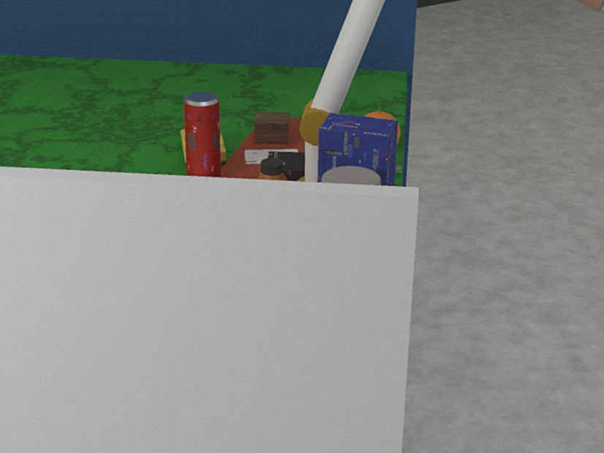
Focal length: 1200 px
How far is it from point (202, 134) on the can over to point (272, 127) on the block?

Roughly 0.7 feet.

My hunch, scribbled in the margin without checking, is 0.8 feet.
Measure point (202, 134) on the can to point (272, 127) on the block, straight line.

Roughly 0.7 feet.

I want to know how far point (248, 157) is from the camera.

Roughly 6.3 feet.

